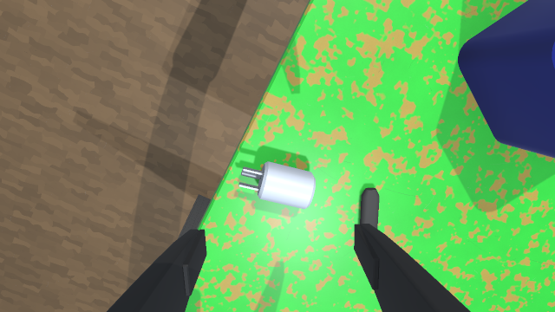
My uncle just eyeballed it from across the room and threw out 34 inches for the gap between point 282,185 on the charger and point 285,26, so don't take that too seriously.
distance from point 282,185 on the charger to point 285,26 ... 31.8 inches
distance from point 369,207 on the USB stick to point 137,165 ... 35.1 inches
